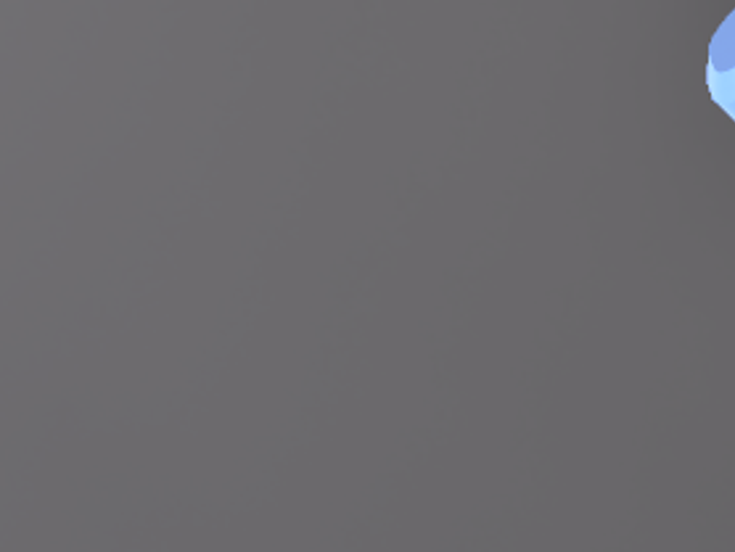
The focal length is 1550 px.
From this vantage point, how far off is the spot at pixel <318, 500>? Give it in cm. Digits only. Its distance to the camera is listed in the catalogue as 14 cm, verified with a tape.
14
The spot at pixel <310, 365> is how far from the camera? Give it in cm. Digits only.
13.4
